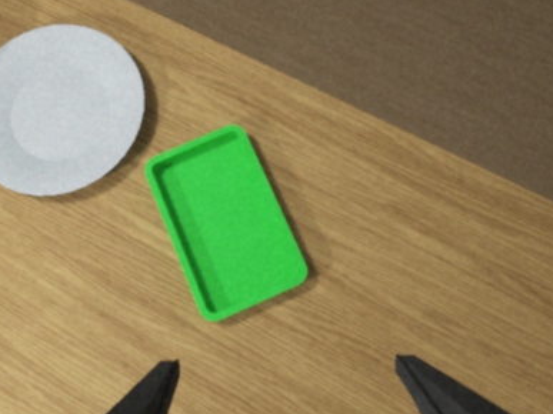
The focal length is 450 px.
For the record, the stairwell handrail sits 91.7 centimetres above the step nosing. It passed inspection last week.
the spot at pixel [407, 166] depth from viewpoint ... 45.6 centimetres
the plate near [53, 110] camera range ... 47.1 centimetres
